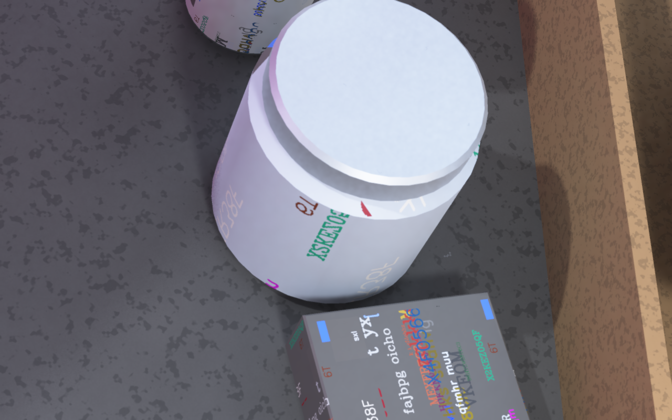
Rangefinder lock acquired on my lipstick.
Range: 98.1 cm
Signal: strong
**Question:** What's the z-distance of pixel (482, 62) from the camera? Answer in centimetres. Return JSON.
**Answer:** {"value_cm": 68.4}

